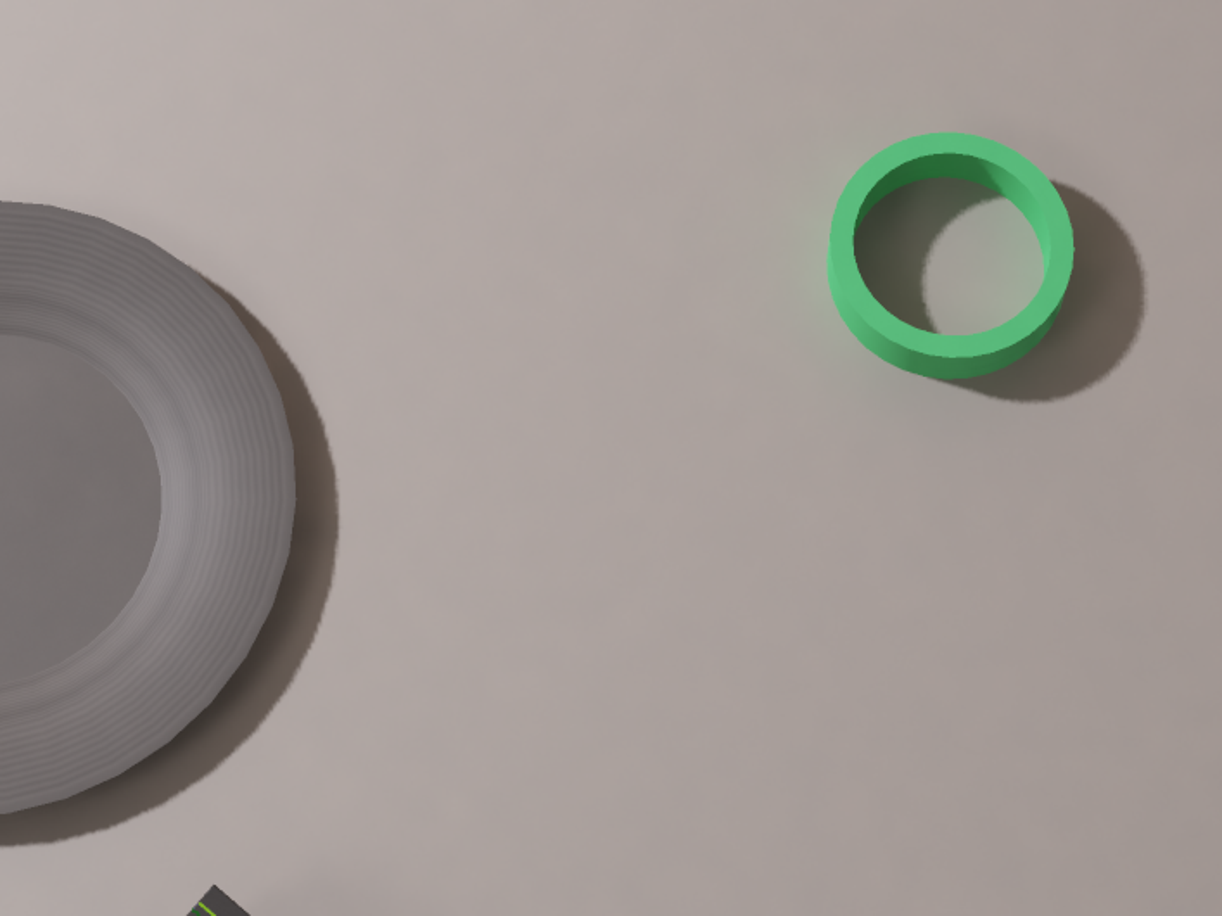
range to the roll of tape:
4.8ft
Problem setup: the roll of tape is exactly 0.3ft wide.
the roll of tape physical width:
0.3ft
